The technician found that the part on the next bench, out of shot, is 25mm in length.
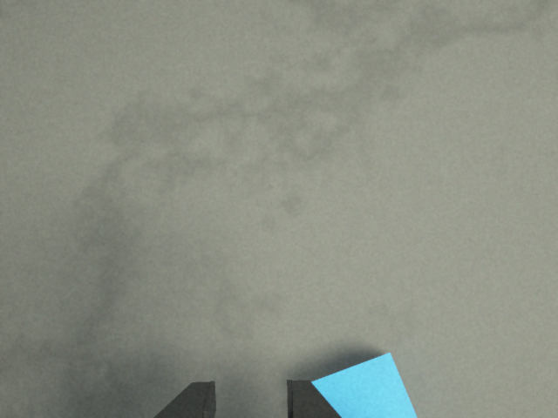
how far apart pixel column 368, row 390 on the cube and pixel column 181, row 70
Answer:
176mm
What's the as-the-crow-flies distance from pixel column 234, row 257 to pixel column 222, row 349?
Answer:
39mm
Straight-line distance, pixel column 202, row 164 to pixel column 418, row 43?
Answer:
115mm
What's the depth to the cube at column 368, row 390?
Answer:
157mm
